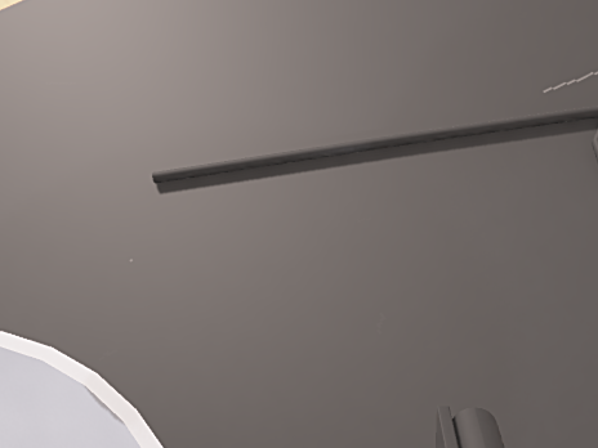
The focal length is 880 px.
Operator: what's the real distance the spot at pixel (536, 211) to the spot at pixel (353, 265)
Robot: 4.8 cm
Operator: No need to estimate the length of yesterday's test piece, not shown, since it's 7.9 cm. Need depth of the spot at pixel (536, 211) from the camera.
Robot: 21.7 cm
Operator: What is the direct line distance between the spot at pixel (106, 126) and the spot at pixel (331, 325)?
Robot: 10.1 cm
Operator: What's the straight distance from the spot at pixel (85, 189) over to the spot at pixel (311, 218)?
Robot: 6.7 cm
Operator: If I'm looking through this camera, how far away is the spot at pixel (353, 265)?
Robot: 21.8 cm
